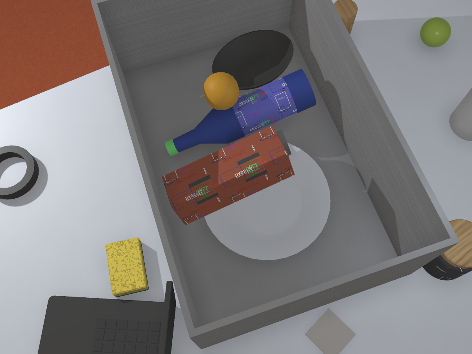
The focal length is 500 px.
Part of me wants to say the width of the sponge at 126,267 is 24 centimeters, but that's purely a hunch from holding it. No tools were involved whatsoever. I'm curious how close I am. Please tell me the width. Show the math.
Depth ≈ 89.2 cm
Edges: (109, 270), (144, 264)
Size in pixels = √((144 − 109)² + (270 − 264)²) = 36 px
Real size = depth × size in pixels ÷ focal length = 89.2 × 36 ÷ 500 = 6.4 cm
